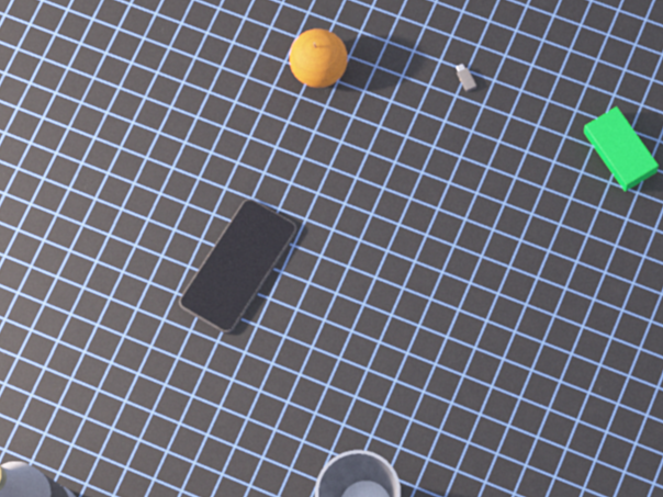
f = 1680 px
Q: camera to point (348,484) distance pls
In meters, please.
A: 1.75 metres
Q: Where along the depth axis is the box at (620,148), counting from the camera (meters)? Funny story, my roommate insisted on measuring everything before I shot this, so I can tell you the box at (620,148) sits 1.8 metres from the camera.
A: 1.8 metres
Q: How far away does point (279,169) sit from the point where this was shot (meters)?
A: 1.86 metres
